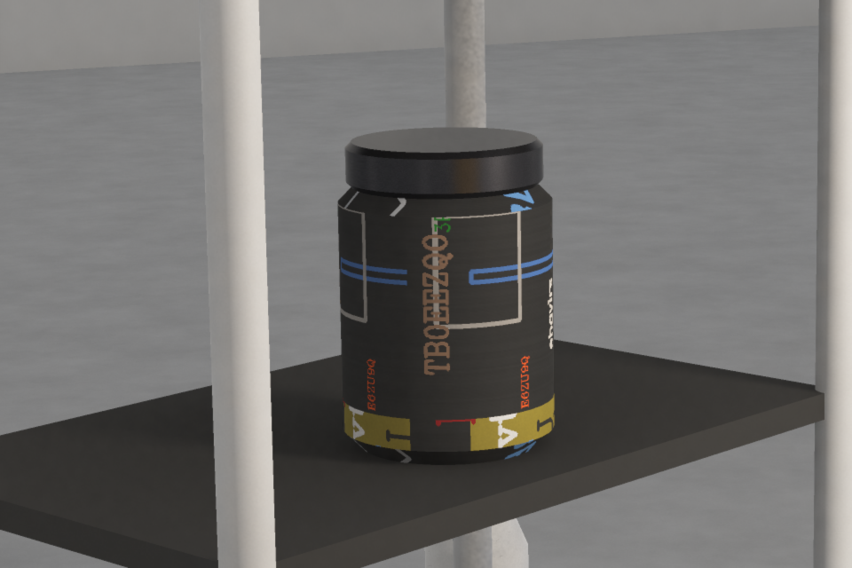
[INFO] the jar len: 11.5 cm.
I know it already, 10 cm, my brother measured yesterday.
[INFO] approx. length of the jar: 10 cm.
